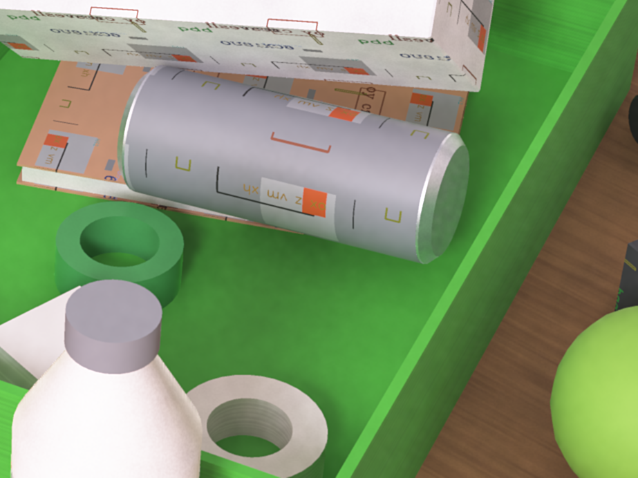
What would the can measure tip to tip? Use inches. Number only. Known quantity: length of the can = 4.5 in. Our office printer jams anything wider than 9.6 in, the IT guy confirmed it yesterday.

4.5

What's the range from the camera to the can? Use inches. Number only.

35.3

